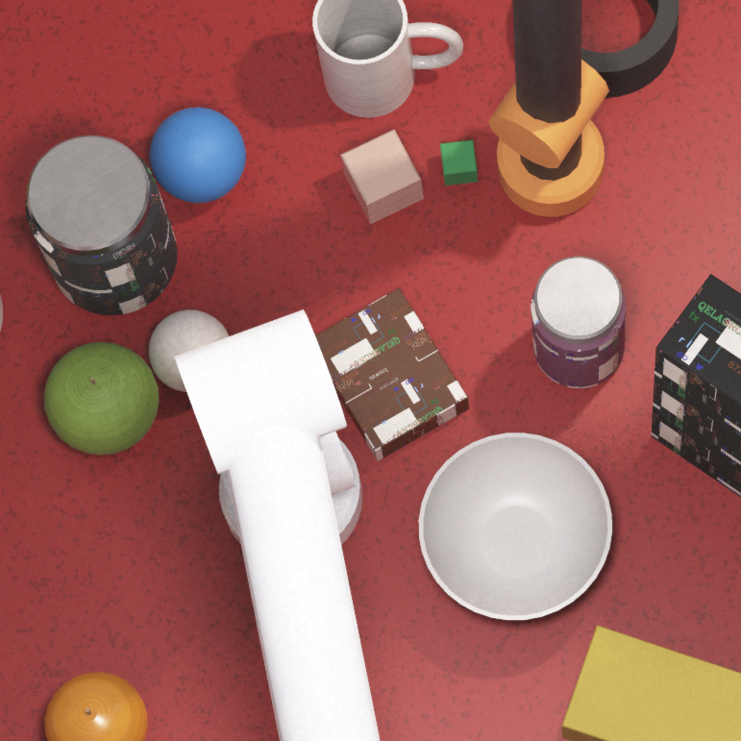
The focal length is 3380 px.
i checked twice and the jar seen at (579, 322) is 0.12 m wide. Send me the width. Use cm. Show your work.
True span ≈ 12.0 cm (your figure)
Answer: 12.0 cm
